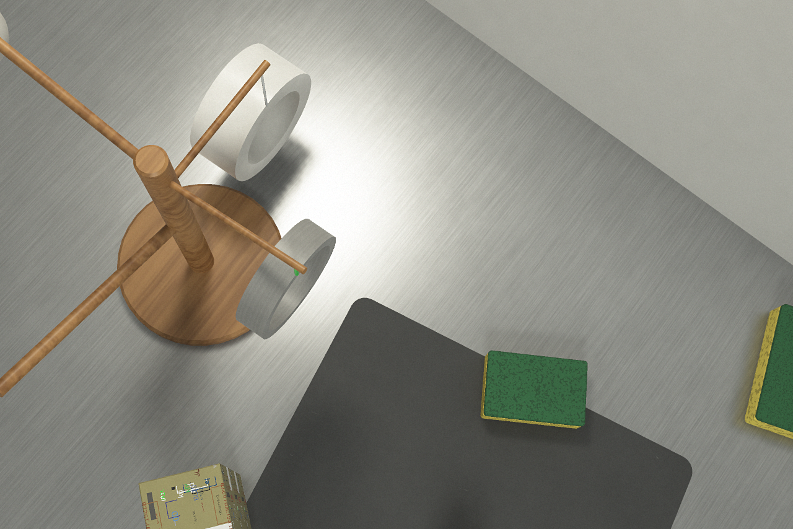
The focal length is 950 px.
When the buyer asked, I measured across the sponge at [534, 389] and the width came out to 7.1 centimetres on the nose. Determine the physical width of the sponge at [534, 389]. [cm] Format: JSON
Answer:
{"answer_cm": 7.1}
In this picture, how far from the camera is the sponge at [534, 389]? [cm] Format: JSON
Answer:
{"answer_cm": 98.7}
